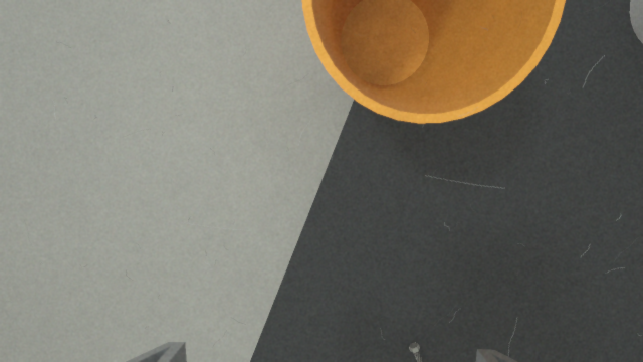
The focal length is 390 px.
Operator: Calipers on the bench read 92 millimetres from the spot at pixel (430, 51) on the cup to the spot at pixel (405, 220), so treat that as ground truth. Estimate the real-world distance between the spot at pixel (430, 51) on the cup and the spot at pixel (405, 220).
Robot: 92 millimetres.
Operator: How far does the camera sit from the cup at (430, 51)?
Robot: 195 millimetres.
